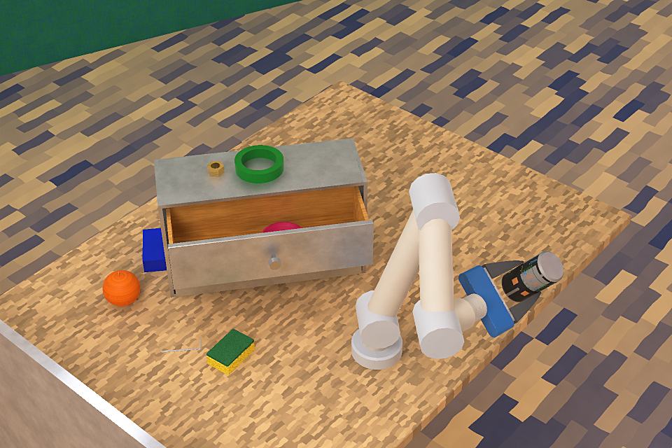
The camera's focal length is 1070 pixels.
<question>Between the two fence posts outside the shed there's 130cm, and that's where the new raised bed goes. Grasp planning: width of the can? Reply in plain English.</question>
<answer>Around 6cm across.</answer>
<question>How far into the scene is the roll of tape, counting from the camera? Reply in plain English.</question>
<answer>Somewhere near 224cm.</answer>
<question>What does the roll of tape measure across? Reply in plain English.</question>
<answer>I'd estimate 10cm.</answer>
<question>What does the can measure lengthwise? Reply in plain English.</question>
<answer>It's about 13cm long.</answer>
